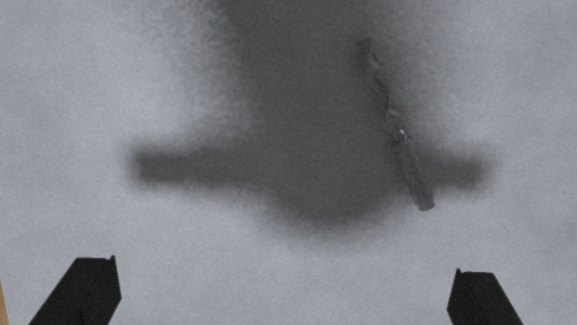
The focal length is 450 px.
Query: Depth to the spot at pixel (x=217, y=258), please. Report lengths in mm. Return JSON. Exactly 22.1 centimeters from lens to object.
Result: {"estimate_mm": 221}
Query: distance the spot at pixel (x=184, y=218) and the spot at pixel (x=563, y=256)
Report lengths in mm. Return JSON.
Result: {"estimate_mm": 189}
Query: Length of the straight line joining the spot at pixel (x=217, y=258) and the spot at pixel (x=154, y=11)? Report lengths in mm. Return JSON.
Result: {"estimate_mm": 115}
